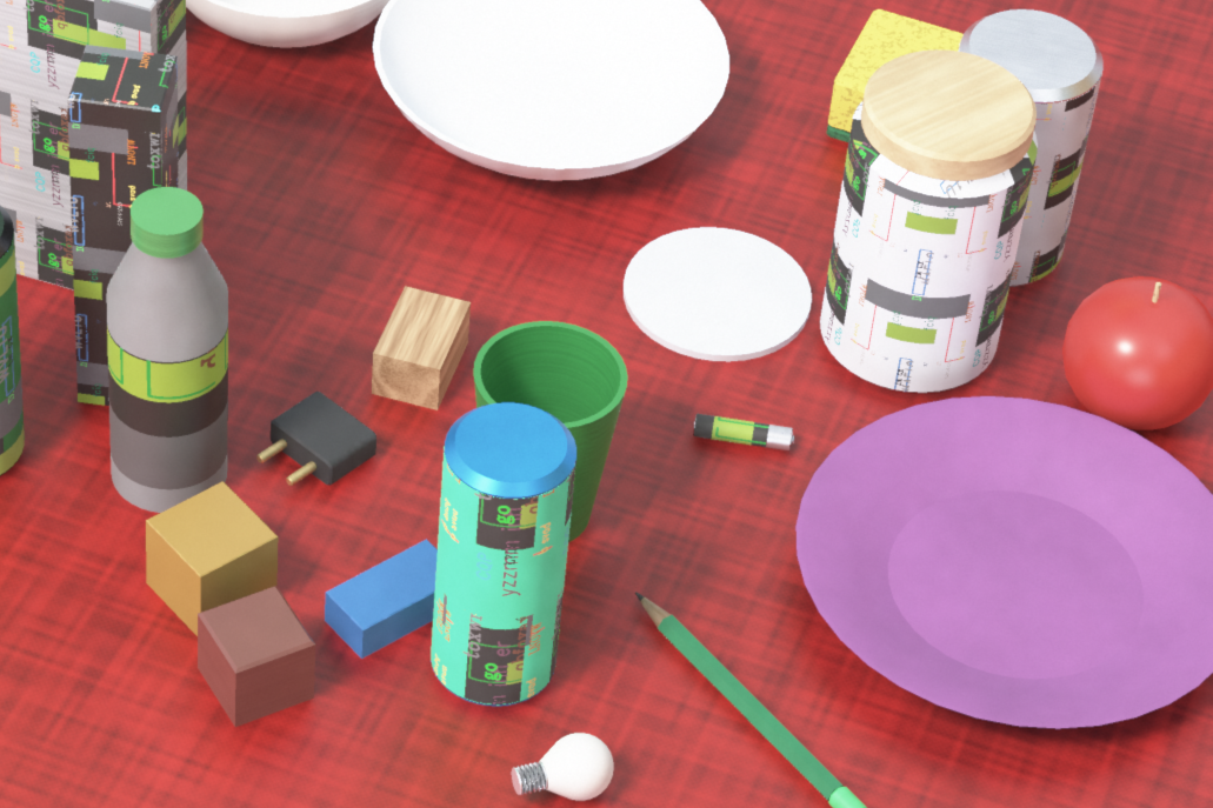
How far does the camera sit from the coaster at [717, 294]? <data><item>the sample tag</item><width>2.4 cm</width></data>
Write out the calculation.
Actual size ~ 8.8 cm
Endpoints: (624, 294), (810, 294)
Size in pixels = 810 - 624 = 186 px
Focal length ~ 3660 px
Distance from the camera = focal length * actual size / size in pixels = 3660 * 8.8 / 186 = 173.2 cm
